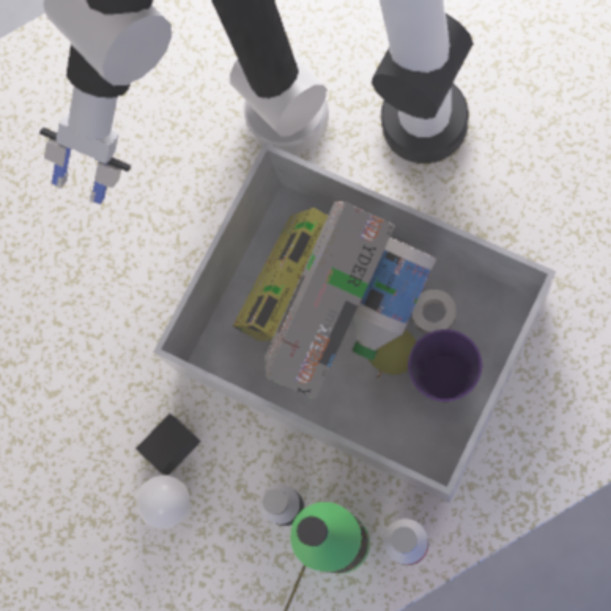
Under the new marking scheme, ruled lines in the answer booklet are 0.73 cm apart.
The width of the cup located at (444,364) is 9 cm.
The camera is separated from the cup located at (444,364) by 137 cm.
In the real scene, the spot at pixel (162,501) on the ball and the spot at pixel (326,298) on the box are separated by 35 cm, point to point.
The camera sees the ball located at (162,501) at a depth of 130 cm.
